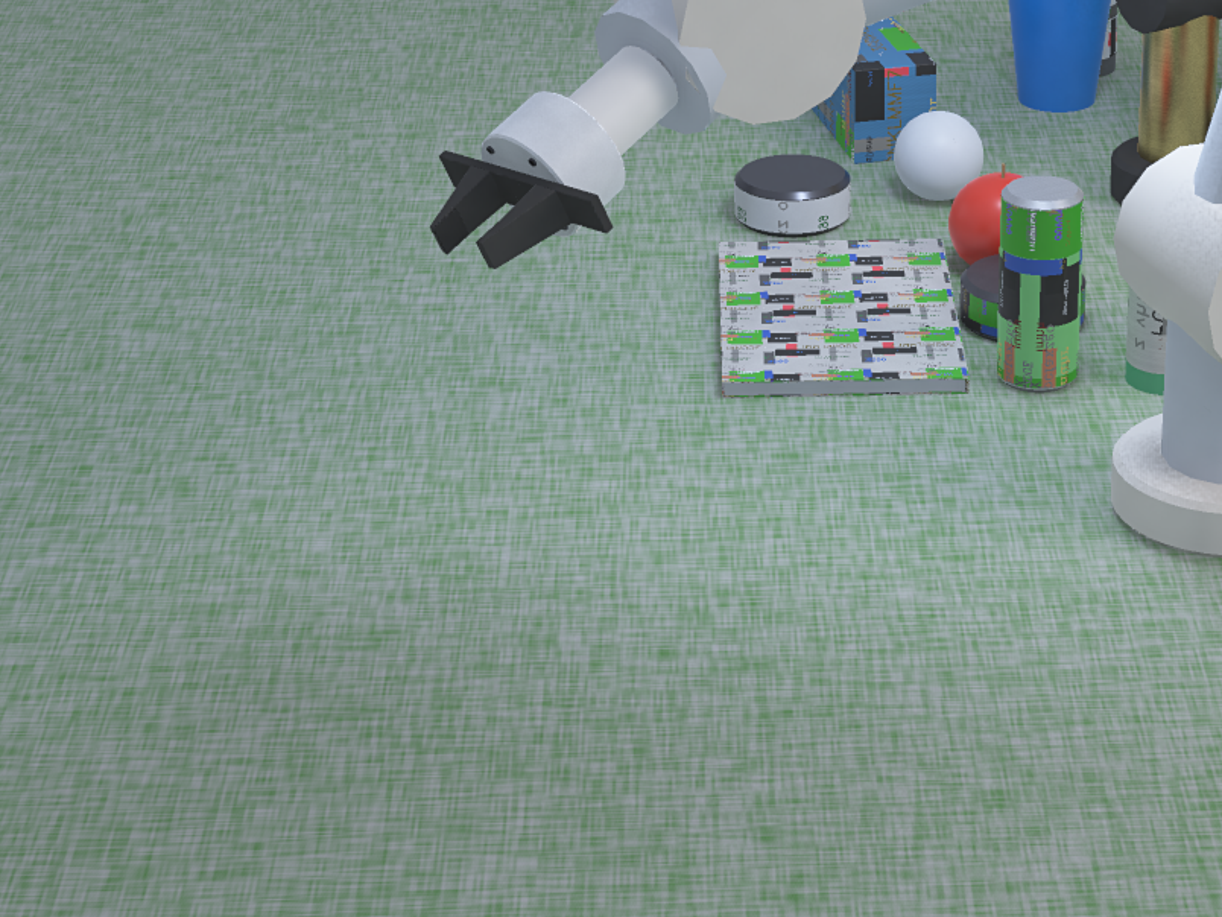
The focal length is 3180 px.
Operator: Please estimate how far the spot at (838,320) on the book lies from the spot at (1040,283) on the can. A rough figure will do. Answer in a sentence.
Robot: That's roughly 17 cm.
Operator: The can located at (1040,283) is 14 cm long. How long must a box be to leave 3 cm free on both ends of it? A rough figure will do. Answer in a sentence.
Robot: Going by the figure you gave, it's 20 cm.
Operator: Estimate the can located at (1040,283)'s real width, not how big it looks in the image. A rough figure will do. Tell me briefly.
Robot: 5 cm wide.
